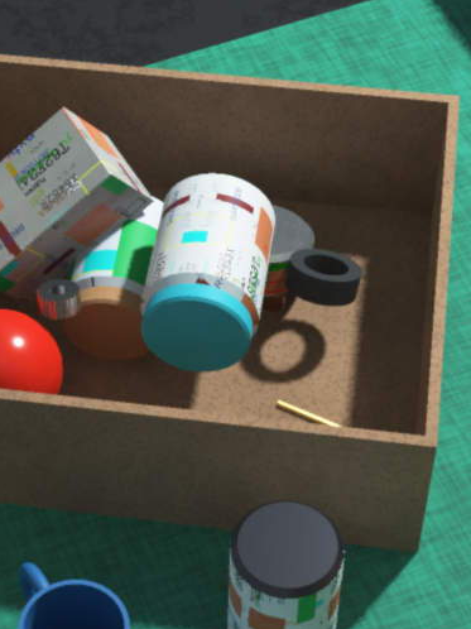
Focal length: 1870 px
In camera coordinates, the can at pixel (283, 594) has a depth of 106.6 cm.
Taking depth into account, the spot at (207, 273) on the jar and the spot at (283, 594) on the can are 22.2 cm apart.
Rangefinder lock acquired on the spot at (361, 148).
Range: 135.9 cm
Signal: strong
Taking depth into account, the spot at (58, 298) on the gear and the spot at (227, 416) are 16.8 cm apart.
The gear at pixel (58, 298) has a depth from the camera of 124.3 cm.
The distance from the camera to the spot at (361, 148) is 135.9 cm.
